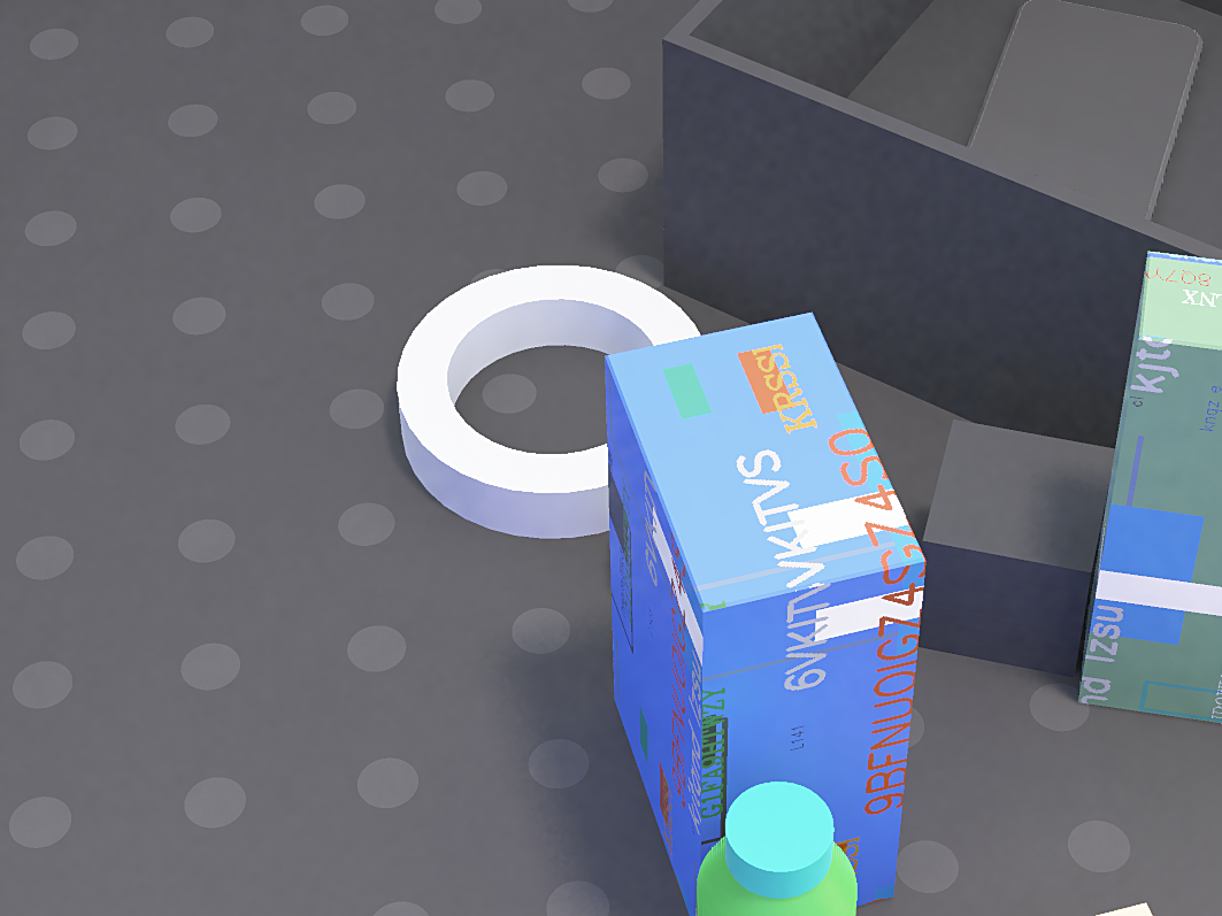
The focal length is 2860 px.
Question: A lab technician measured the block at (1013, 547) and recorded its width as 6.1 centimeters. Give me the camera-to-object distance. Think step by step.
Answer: Physical size ≈ 6.1 cm (as stated)
Edge pixels: (925, 532), (1096, 563)
Apparent size = √((1096 - 925)² + (563 - 532)²) = 174 px
Distance = focal length × physical size / apparent size = 2860 × 6.1 / 174 = 100.3 cm
